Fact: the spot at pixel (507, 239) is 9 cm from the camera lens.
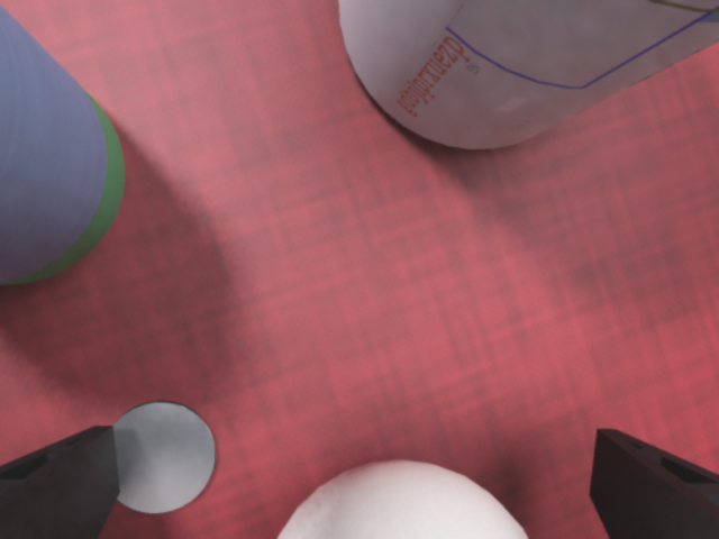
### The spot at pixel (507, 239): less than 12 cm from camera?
Yes.

